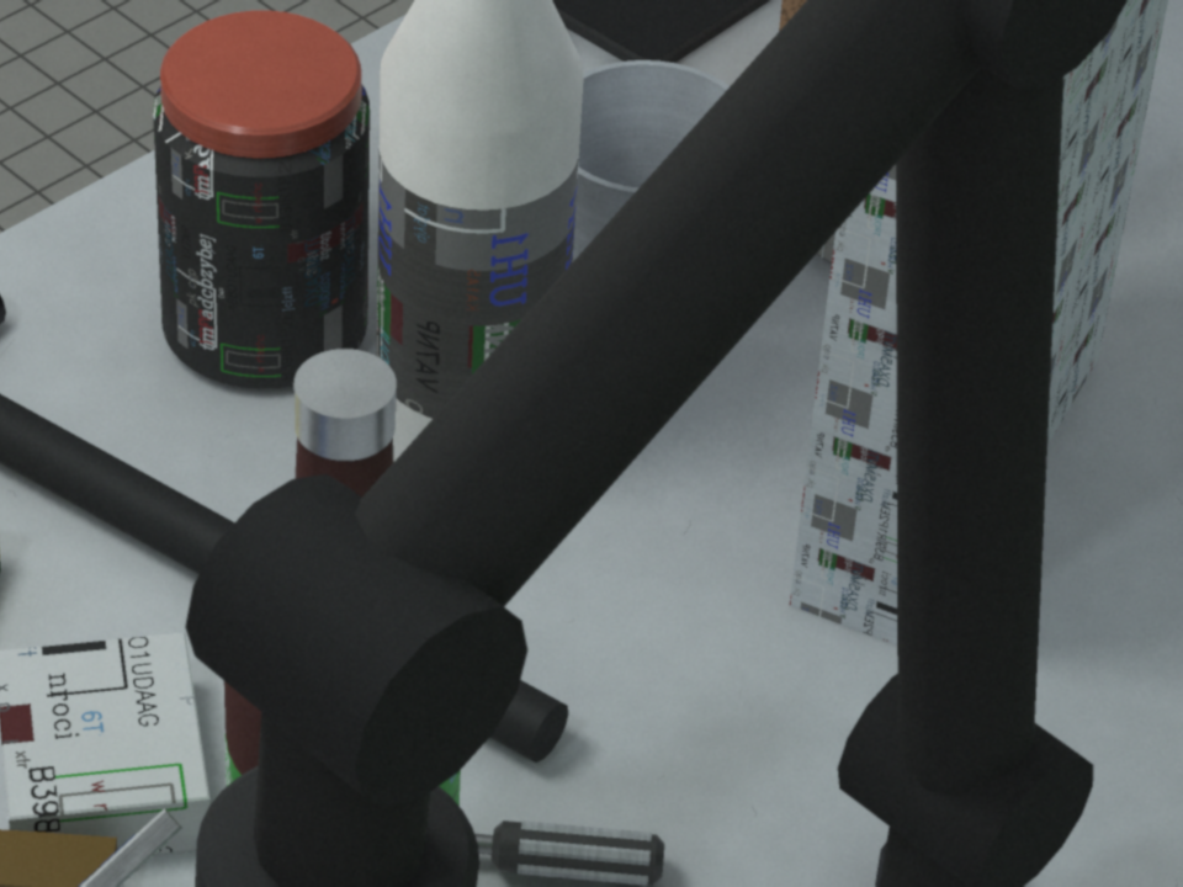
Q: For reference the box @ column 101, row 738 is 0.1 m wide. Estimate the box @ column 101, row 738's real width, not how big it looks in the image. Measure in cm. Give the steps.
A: Physical size ≈ 10.0 cm (from the question)
So the width is 10.0 cm.
